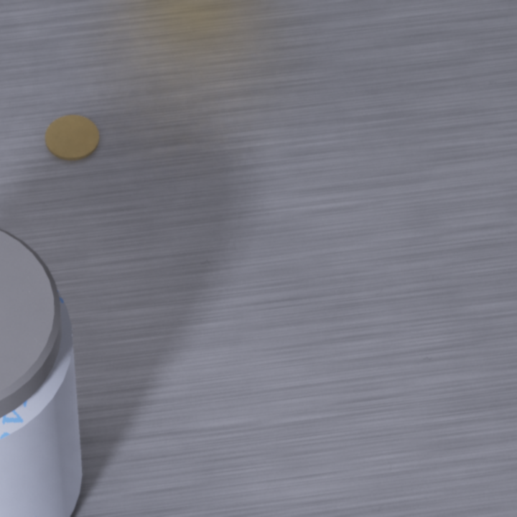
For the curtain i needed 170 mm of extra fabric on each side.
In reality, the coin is 23 mm wide.
